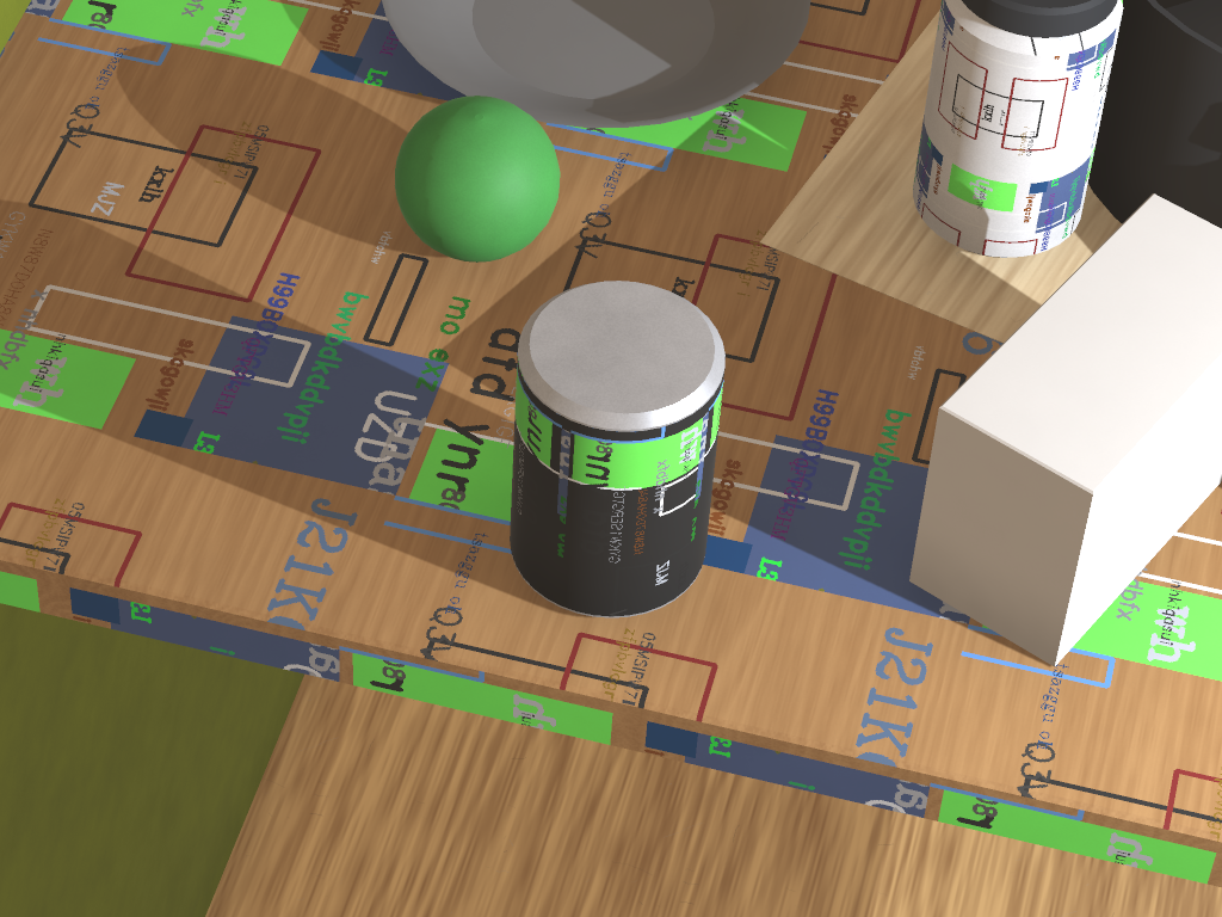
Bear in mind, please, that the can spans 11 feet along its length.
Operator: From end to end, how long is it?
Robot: It looks closer to 0.4 feet, so I'd double-check that 11 feet.
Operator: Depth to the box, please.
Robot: 4.1 feet
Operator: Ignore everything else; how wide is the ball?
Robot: 0.2 feet
